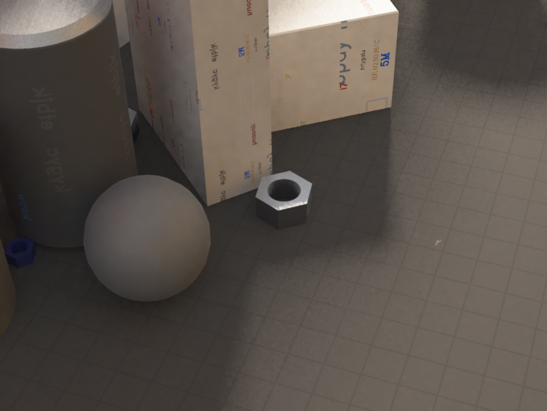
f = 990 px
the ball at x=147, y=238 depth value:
42 centimeters
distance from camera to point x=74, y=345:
44 centimeters
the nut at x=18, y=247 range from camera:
48 centimeters
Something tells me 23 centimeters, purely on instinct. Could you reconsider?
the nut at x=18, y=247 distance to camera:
48 centimeters
